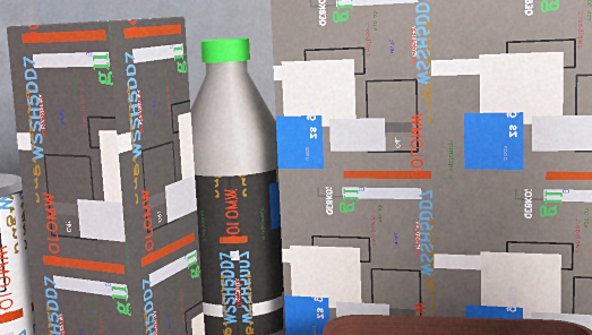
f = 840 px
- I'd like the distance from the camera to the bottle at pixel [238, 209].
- approx. 503mm
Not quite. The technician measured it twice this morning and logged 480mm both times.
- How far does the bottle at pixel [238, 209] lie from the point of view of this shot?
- 480mm
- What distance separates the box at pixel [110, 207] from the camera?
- approx. 417mm
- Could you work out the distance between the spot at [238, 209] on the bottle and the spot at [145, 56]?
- approx. 107mm
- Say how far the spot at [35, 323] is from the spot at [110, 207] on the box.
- approx. 90mm
